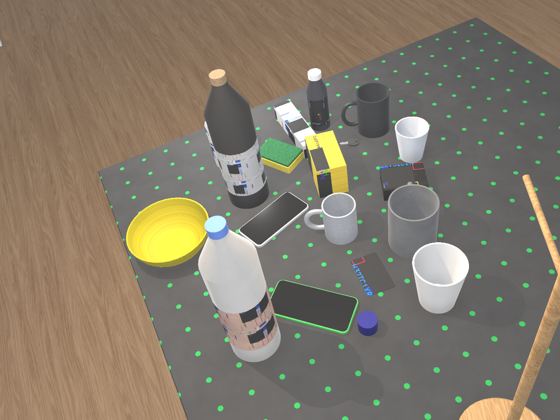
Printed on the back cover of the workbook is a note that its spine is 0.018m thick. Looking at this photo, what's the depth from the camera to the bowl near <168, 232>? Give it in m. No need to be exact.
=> approximately 1.2m
